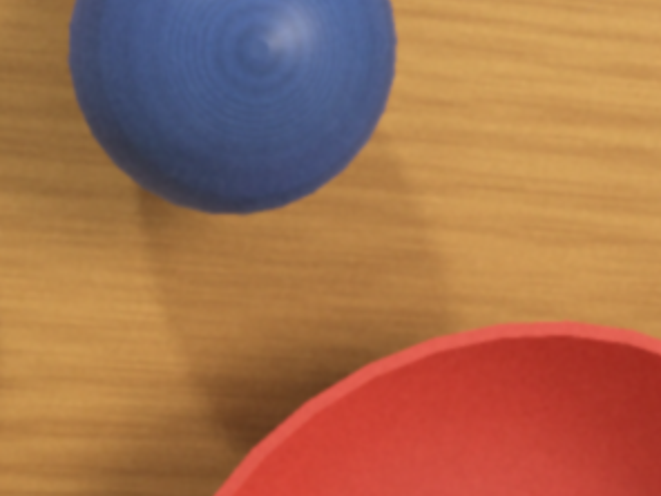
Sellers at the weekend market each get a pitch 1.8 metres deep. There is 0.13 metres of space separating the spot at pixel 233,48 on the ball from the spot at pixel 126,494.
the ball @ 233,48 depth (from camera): 0.212 metres
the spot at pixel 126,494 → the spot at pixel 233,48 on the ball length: 0.13 metres
